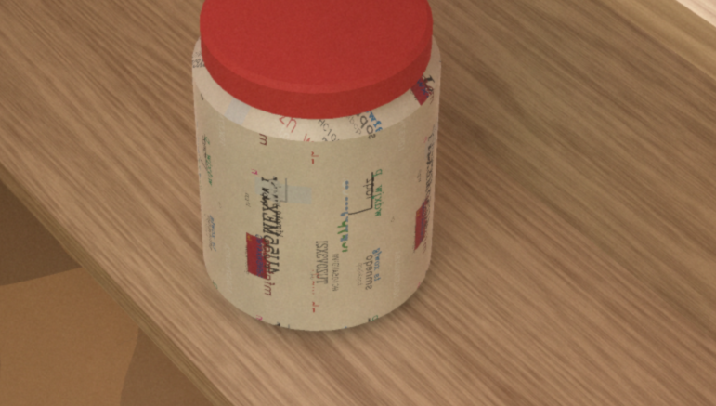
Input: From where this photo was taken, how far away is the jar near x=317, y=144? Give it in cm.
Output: 63
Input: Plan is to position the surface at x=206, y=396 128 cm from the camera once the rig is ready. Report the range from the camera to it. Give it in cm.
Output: 69
